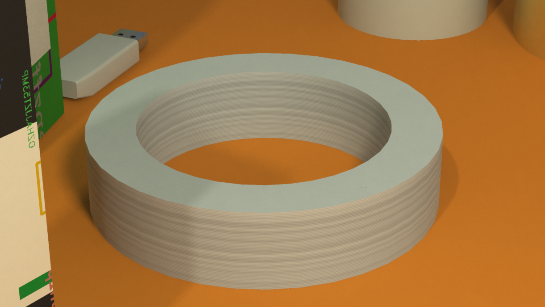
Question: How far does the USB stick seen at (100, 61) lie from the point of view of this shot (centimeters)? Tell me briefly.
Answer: Around 48 centimeters.

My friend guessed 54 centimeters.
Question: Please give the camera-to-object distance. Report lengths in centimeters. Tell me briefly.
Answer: Roughly 48 centimeters.

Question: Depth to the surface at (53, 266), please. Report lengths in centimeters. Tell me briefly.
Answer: Roughly 37 centimeters.

